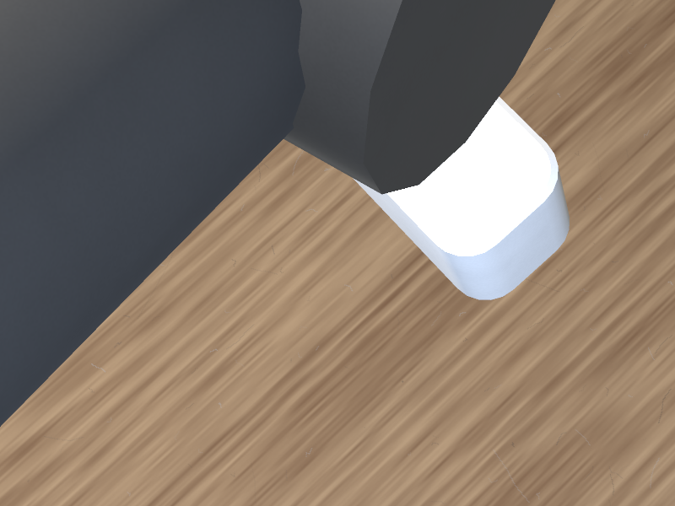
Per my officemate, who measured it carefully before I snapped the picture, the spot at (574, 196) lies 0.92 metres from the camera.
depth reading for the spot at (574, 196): 0.92 metres
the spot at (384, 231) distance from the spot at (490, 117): 0.5 metres
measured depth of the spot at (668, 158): 0.93 metres
